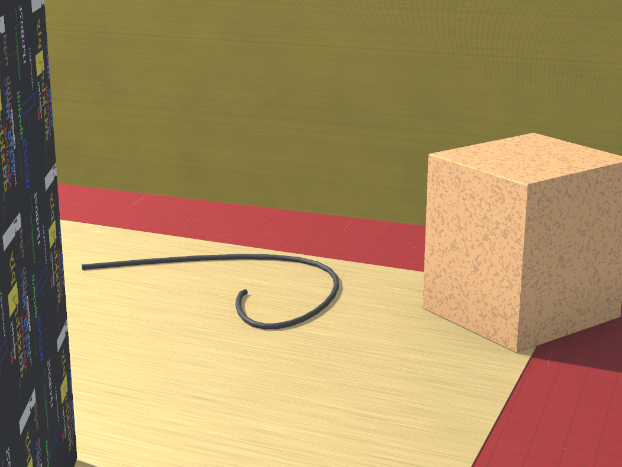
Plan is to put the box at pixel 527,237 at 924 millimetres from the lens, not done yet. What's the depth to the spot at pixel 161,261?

785 millimetres

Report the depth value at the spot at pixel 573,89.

1019 millimetres

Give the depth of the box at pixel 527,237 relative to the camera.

630 millimetres

